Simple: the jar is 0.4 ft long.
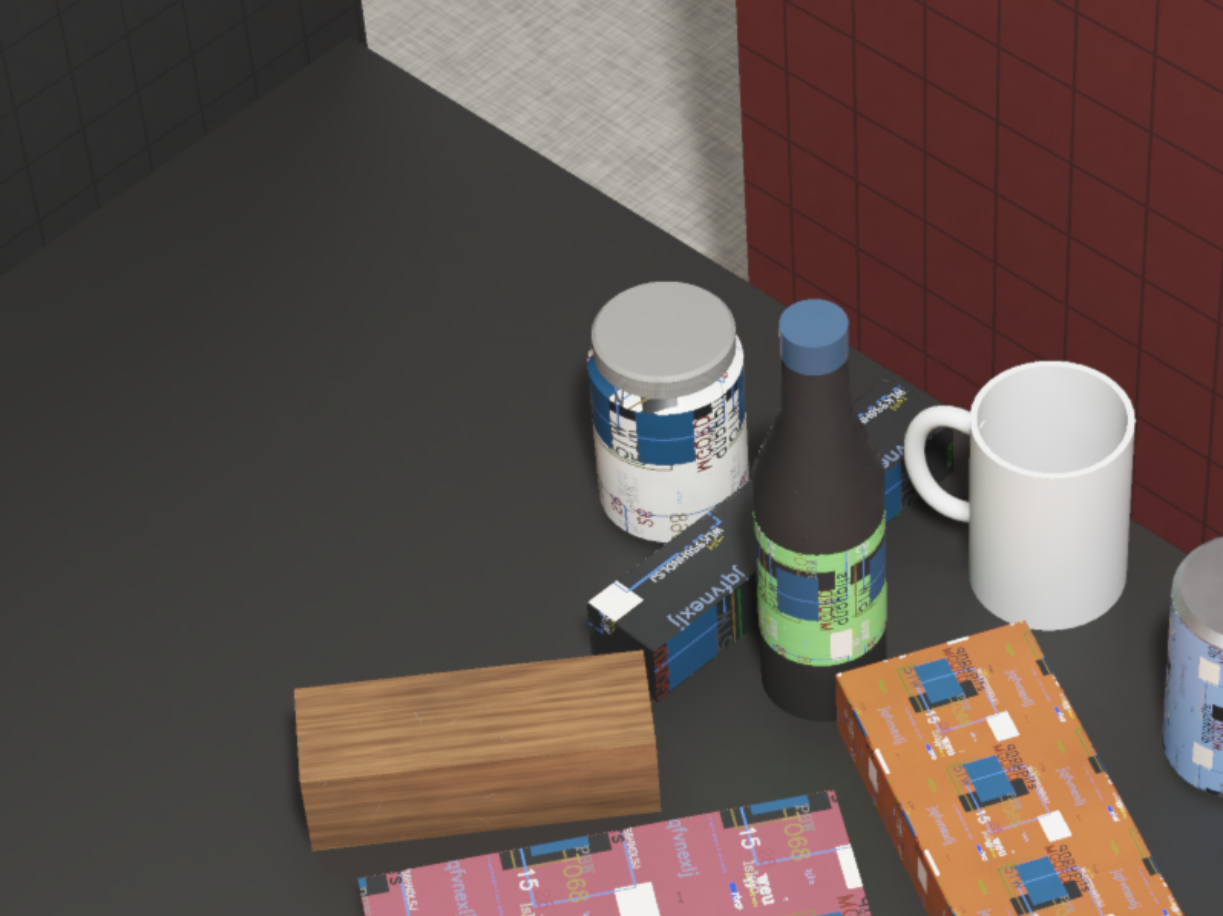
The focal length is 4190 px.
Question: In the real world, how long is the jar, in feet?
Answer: 0.4

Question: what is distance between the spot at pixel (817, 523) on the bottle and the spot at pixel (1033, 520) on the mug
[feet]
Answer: 0.4

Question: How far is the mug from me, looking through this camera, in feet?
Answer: 6.4

